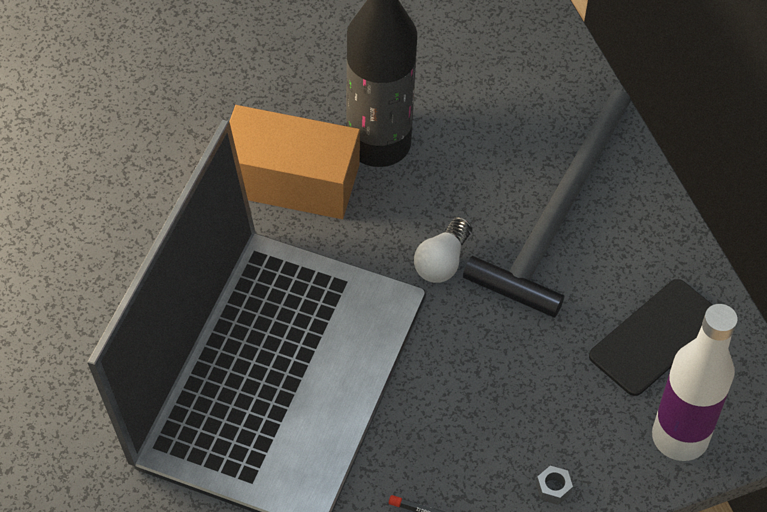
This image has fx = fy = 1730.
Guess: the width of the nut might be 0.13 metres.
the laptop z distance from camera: 1.84 metres
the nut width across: 0.04 metres
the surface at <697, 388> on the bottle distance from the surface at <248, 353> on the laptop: 0.48 metres
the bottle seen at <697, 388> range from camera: 1.68 metres
